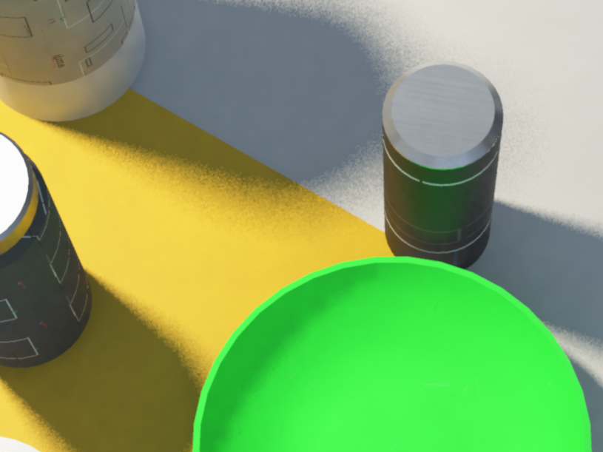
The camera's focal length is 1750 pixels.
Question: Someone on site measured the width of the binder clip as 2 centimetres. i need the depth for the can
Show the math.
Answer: Real size ≈ 5.1 cm
Opposite edges: (383, 156), (496, 170)
Apparent size = sqrt((496 - 383)^2 + (170 - 156)^2) = 114 px
Distance from the camera = focal length * real size / apparent size = 1750 * 5.1 / 114 = 78.3 cm
